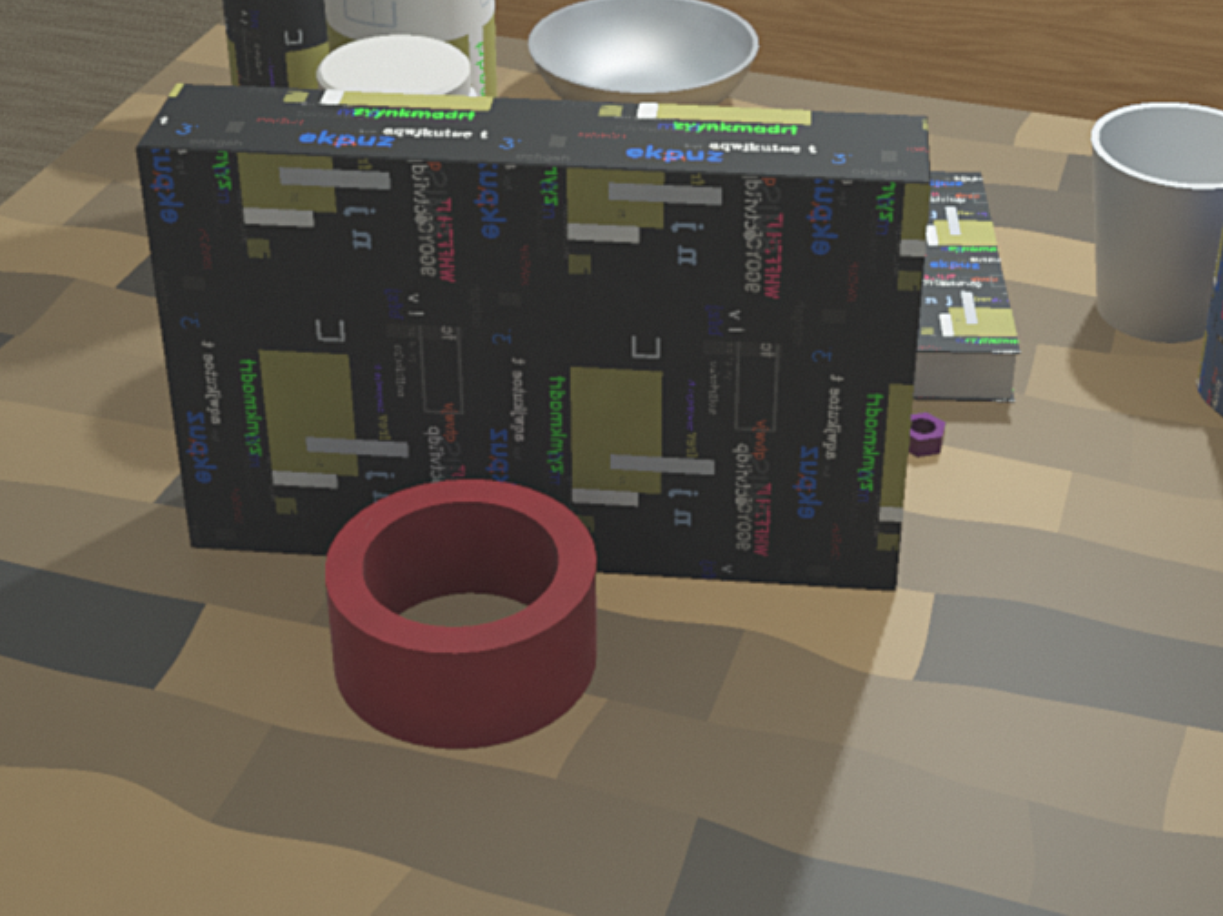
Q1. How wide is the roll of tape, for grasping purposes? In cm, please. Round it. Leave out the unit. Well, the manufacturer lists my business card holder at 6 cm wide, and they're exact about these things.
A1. 10

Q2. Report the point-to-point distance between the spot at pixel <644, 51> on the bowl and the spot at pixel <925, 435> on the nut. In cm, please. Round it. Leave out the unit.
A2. 42

